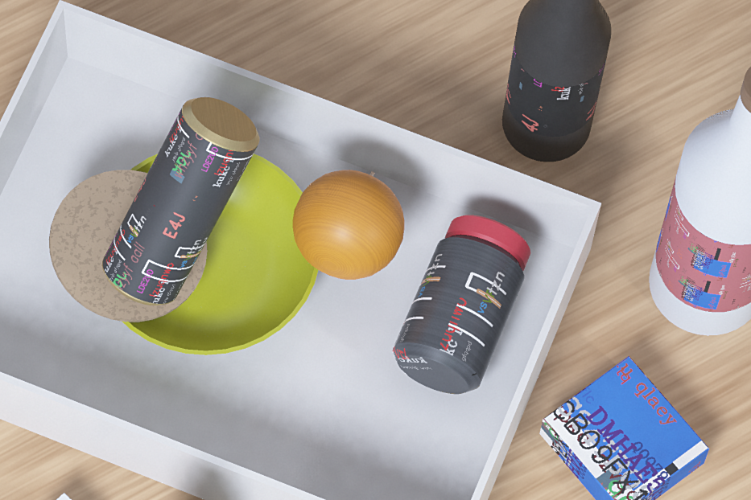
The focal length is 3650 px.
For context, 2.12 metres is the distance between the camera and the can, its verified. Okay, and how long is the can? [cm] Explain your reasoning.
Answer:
Distance = 212.0 cm, as given
Edge pixels: (130, 298), (231, 105)
Size in the image = √((231 - 130)² + (298 - 105)²) = 218 px
Actual size = distance · size in the image / focal length = 212.0 · 218 / 3650 = 12.7 cm
